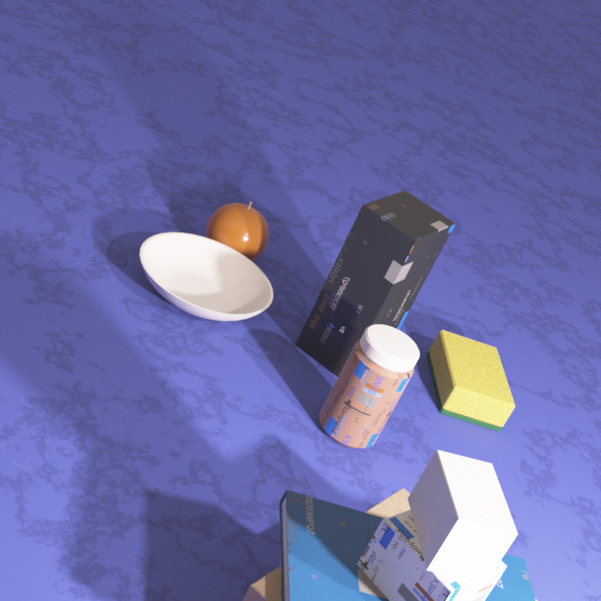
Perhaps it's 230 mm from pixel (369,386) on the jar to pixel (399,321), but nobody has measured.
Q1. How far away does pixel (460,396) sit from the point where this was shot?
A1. 1221 mm

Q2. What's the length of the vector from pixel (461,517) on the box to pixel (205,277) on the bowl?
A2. 566 mm

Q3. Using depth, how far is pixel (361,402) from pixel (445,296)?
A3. 415 mm

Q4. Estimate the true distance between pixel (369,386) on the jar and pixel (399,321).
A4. 185 mm

